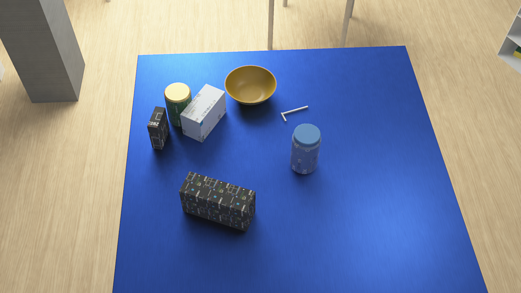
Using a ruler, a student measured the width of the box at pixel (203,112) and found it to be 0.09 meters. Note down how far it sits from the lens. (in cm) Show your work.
True size = 9.0 cm, as given
Opposite edges: (190, 102), (217, 122)
Size in the image = sqrt((217 - 190)^2 + (122 - 102)^2) = 34 px
Focal length: about 530 px
Distance = focal length * true size / size in the image = 530 * 9.0 / 34 = 140.3 cm
